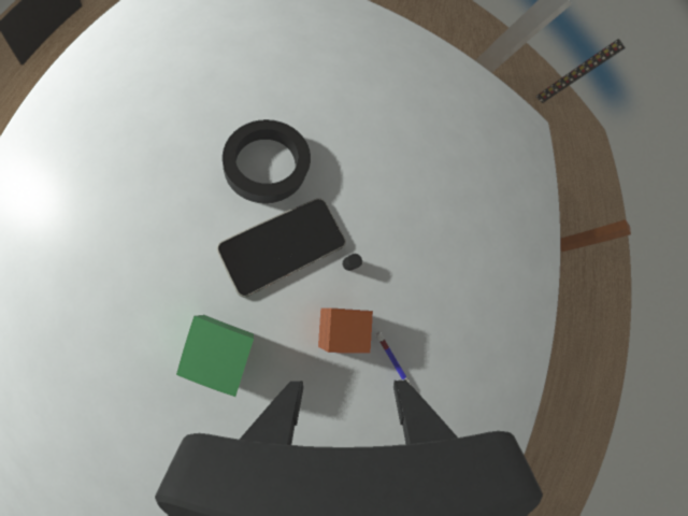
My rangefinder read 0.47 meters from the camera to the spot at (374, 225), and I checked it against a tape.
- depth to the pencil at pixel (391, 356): 0.43 meters.
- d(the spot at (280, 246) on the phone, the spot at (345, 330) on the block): 0.15 meters.
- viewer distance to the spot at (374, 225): 0.47 meters.
